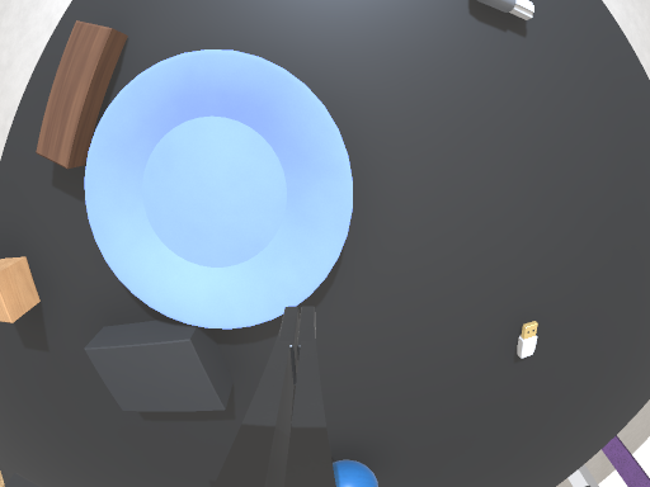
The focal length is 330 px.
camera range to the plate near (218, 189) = 0.17 meters
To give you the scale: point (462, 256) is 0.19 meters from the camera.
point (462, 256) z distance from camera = 0.19 meters
